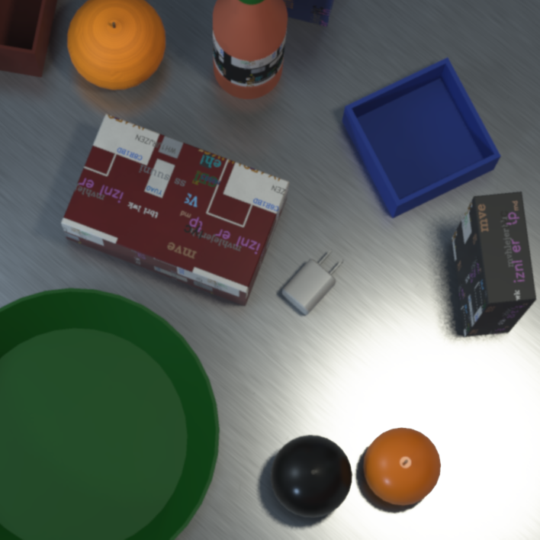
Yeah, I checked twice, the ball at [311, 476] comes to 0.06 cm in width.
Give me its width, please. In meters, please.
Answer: Roughly 0.06 meters. The 0.06 cm figure must have the wrong number or unit.
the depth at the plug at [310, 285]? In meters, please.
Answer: Its depth is about 1.75 meters.
